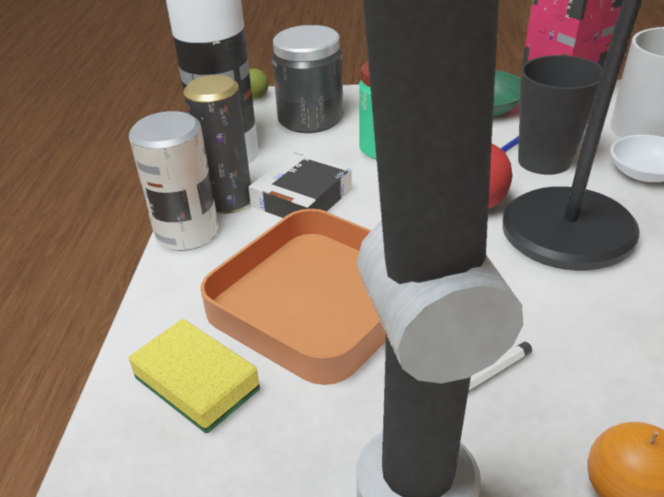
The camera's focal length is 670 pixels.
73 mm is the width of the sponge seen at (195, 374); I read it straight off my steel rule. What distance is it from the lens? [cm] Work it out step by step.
Physical size ~ 7.3 cm (your figure)
Endpoints: (169, 404), (218, 341)
Apparent size = sqrt((218 - 169)**2 + (404 - 341)**2) = 80 px
Depth = focal length * physical size / apparent size = 670 * 7.3 / 80 = 61.1 cm
